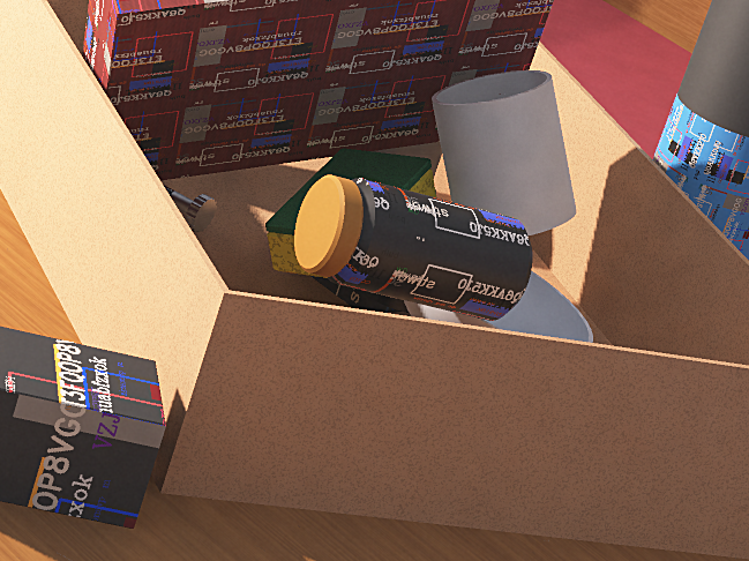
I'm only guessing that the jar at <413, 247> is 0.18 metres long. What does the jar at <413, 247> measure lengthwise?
About 0.14 metres, I think.
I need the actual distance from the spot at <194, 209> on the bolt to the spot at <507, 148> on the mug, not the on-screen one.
Somewhere around 0.23 metres.
